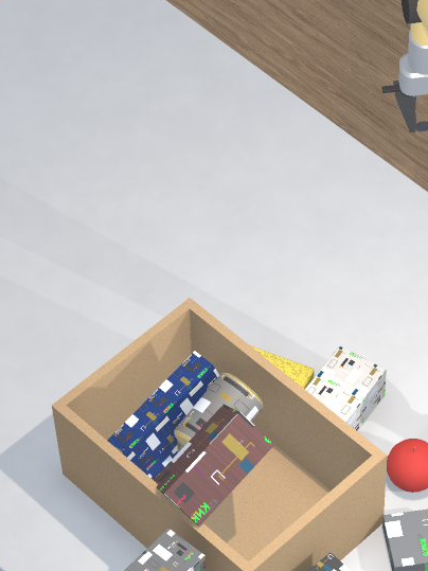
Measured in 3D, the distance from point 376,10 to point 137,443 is 2.16 meters.
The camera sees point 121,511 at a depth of 2.99 meters.
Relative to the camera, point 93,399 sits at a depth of 2.99 meters.
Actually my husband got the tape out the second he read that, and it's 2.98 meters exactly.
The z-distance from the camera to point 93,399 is 2.98 meters.
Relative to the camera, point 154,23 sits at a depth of 3.61 meters.
